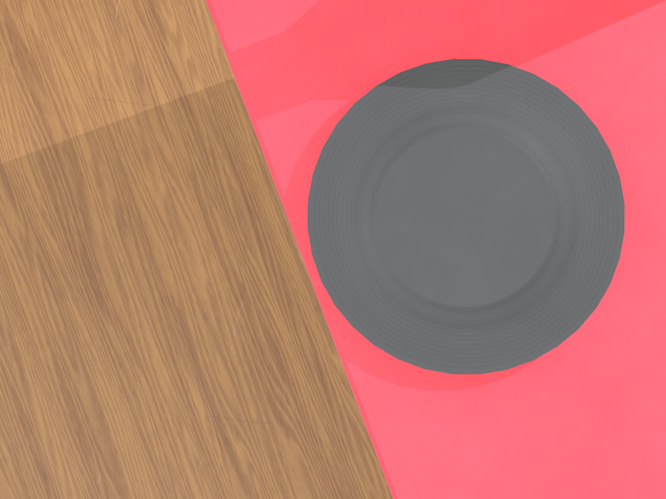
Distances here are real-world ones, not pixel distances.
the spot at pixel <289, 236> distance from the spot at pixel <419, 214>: 83 centimeters.
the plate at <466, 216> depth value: 157 centimeters.
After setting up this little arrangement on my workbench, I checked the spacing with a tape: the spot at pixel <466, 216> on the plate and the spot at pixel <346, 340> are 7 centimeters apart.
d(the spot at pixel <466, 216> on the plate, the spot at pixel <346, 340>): 7 centimeters.
